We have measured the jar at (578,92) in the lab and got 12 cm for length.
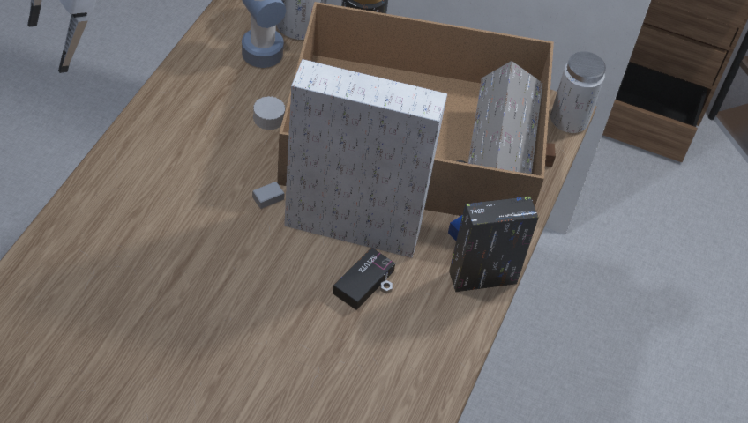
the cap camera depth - 165 cm.
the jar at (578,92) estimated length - 12 cm.
